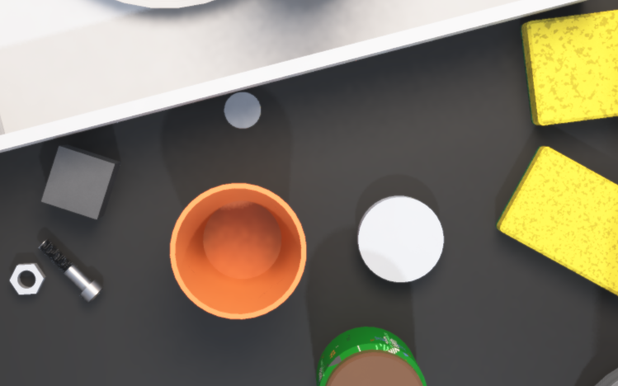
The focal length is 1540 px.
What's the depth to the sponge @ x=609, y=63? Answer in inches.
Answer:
Roughly 38.9in from the viewpoint.
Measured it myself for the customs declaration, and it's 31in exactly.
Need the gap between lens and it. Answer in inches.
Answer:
Depth: 31in.
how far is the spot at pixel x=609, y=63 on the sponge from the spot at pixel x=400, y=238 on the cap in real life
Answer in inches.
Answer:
I get 5.5in.
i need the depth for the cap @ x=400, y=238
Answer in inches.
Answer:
The camera is 31.5in from the cap @ x=400, y=238.
